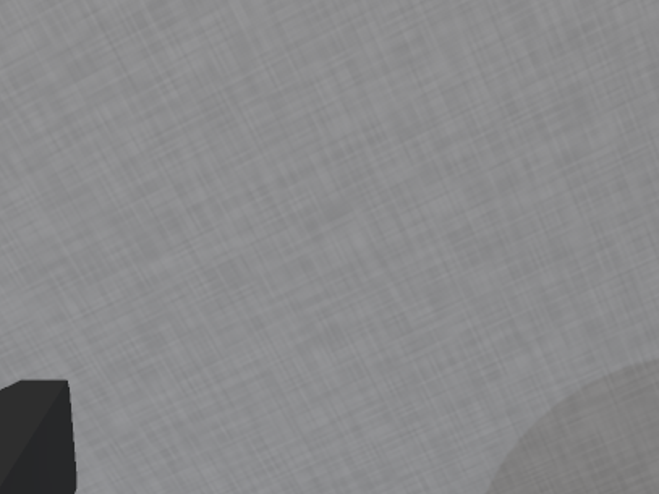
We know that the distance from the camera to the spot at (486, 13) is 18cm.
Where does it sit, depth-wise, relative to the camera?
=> 18cm
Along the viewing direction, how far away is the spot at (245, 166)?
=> 18.8cm
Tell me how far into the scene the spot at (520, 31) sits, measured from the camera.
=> 18.1cm
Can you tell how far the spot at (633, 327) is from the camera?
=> 20.4cm
